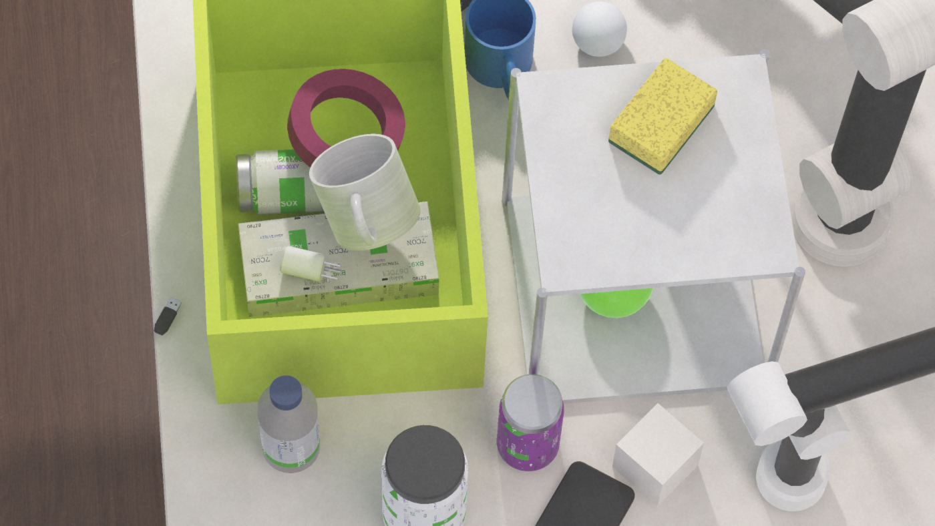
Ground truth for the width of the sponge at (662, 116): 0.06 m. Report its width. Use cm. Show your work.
Physical size ≈ 6.0 cm, as given
Answer: 6.0 cm
